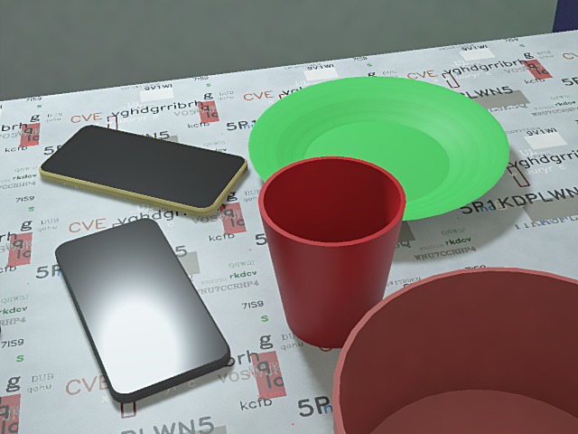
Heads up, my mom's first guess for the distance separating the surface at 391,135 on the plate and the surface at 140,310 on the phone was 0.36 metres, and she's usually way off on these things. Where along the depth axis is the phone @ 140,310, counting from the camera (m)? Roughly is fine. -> It's about 0.54 metres away.
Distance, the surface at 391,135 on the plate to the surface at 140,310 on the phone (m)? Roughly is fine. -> Roughly 0.27 metres in a straight line.
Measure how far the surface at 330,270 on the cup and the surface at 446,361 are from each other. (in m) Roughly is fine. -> About 0.08 metres apart.
